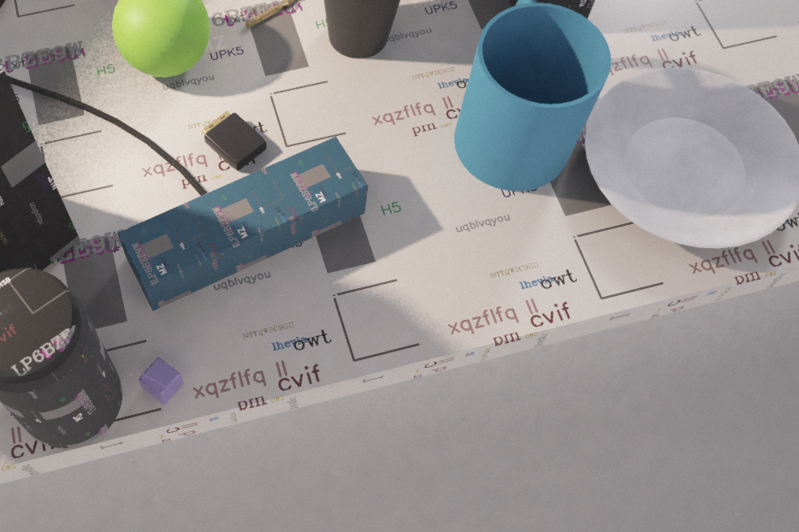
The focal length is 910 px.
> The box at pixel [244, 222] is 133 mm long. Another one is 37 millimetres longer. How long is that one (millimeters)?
170
